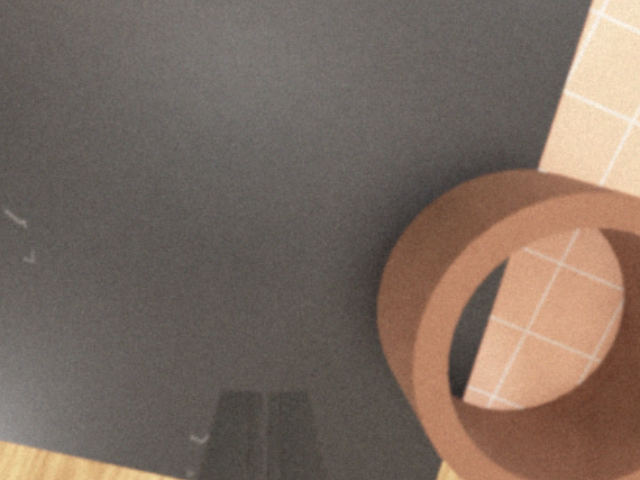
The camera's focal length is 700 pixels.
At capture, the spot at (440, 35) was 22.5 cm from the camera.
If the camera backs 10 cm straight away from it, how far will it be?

32.5 cm

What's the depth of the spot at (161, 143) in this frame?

22.1 cm

